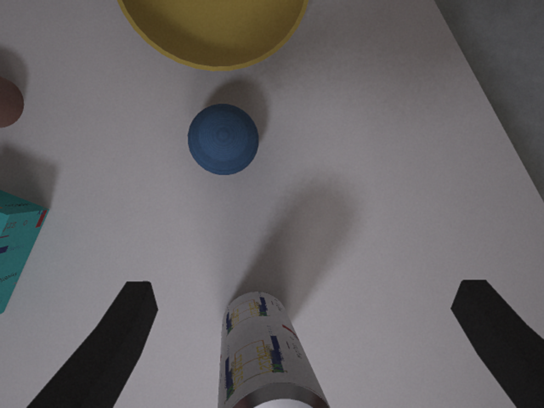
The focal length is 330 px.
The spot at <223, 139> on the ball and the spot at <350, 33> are 14.8 cm apart.
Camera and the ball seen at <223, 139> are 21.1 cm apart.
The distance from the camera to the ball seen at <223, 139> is 21.1 cm.
